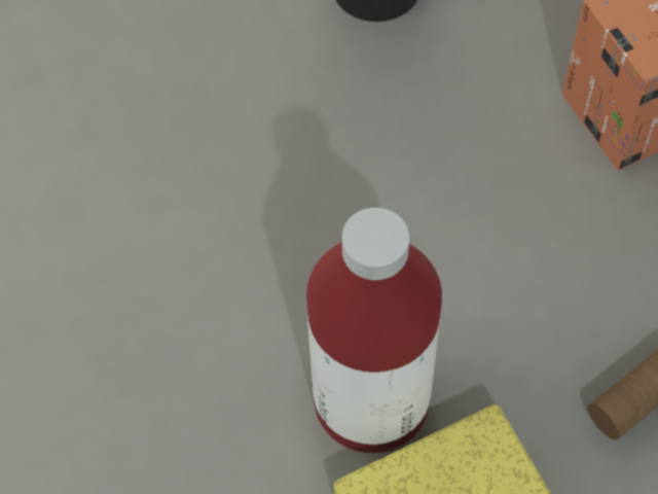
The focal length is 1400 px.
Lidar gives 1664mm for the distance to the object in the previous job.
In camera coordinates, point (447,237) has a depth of 844mm.
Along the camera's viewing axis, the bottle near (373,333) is 655mm out.
